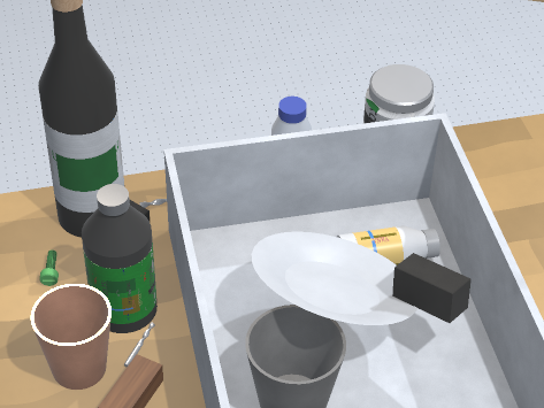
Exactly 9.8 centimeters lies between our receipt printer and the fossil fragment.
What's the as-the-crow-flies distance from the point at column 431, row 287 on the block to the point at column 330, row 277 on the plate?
The straight-line distance between the point at column 431, row 287 on the block and the point at column 330, row 277 on the plate is 10.9 centimeters.
